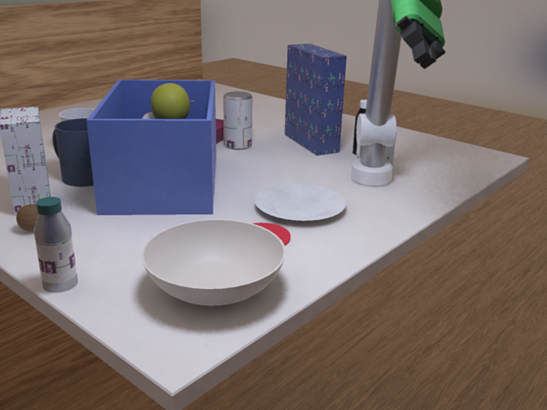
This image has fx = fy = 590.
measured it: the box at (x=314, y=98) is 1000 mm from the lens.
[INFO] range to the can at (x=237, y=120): 1021 mm
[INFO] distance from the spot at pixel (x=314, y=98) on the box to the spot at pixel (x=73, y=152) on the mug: 403 mm
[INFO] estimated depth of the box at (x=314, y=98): 1000 mm
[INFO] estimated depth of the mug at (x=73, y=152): 854 mm
